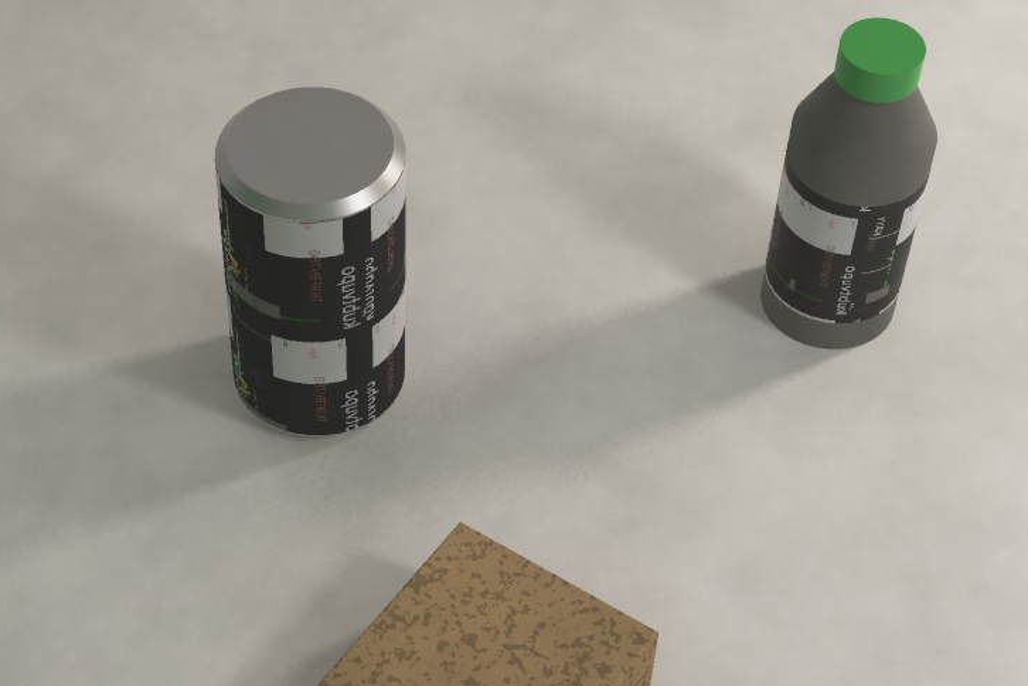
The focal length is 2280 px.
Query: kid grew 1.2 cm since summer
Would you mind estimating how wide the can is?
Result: Probably around 6.4 cm.
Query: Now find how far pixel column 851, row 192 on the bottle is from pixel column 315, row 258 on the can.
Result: Around 19.9 cm.
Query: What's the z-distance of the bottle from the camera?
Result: Approximately 82.3 cm.
